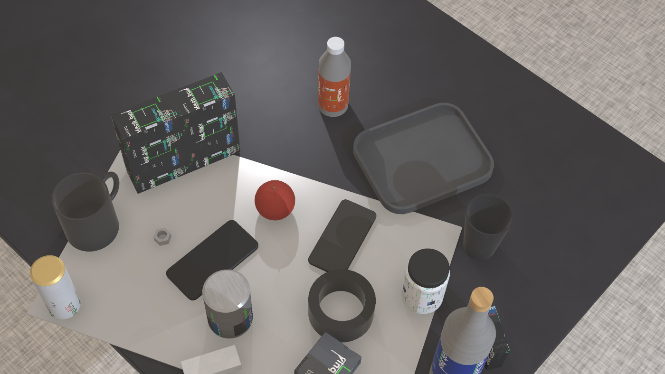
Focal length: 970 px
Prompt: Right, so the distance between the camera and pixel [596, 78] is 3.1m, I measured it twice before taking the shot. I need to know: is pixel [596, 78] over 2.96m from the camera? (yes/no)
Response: Yes.

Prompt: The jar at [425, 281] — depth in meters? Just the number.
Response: 1.66

